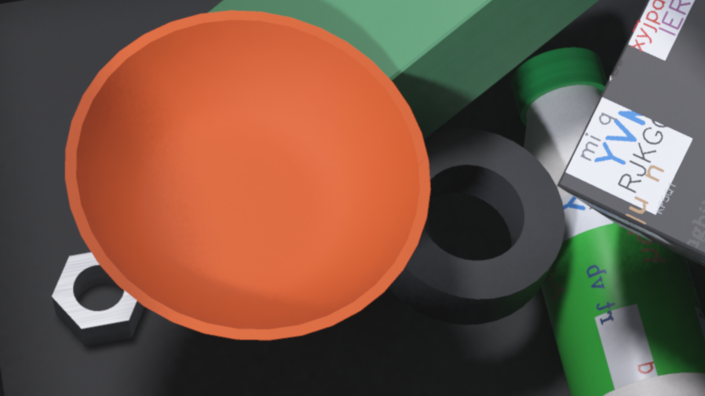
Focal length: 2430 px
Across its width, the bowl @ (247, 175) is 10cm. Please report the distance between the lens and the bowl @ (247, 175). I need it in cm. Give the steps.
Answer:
Physical span = 10.0 cm (given)
Edges: (74, 115), (420, 235)
Span in the image = √((420 − 74)² + (235 − 115)²) = 366 px
Depth = focal length × physical span ÷ span in the image = 2430 × 10.0 ÷ 366 = 66.4 cm
